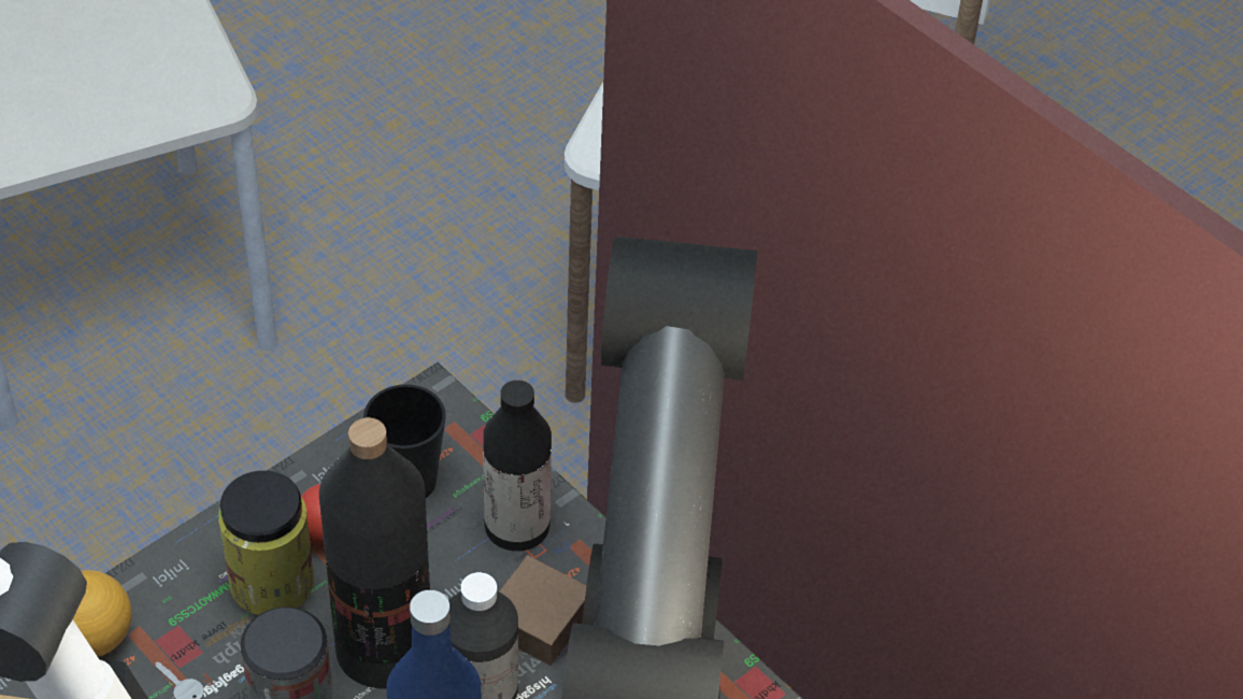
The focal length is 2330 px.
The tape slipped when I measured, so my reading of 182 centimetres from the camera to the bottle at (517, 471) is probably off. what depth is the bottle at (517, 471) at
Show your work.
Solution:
Actual size ≈ 6.0 cm
Opposite edges: (484, 465), (551, 465)
Apparent size = 551 - 484 = 67 px
Distance = focal length · actual size / apparent size = 2330 · 6.0 / 67 = 208.7 cm
